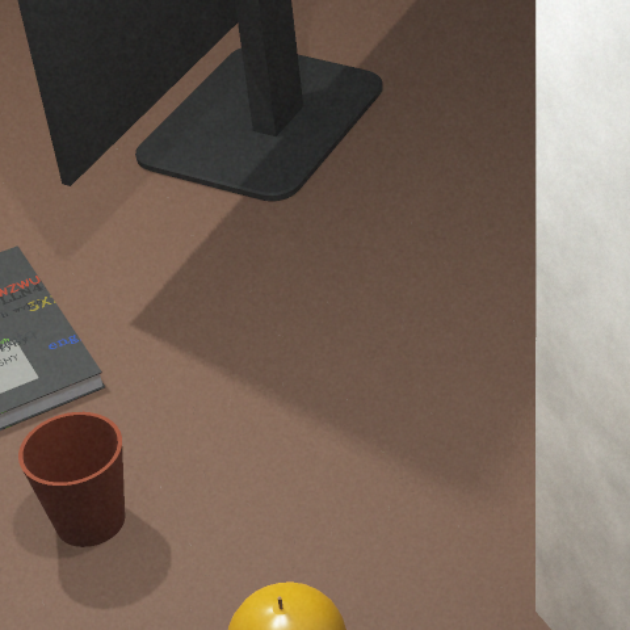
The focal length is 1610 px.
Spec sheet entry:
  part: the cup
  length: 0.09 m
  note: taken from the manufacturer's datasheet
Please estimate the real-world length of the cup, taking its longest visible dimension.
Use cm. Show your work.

Actual size = 9.0 cm (as stated)
So the length is 9.0 cm.
